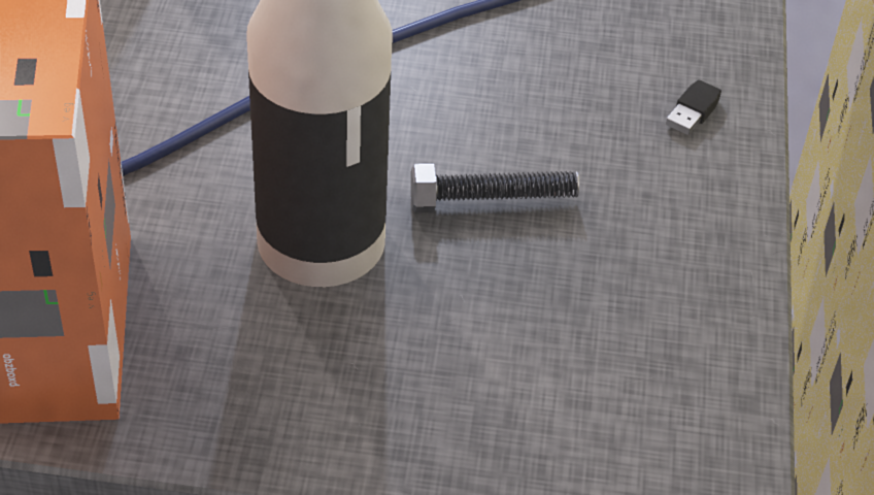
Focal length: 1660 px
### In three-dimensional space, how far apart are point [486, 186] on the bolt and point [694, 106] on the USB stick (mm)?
about 115 mm

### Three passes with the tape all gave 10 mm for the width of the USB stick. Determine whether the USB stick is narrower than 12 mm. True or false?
true

